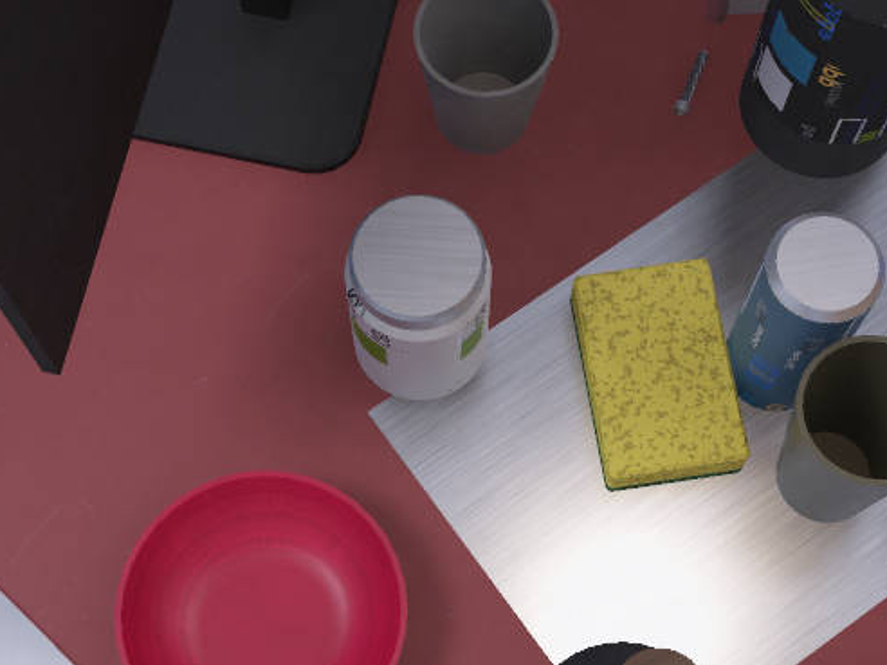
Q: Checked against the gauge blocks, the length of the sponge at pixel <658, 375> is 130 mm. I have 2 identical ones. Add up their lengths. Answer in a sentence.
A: That comes to 260 mm.
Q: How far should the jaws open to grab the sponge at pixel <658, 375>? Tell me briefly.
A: 85 mm wide.
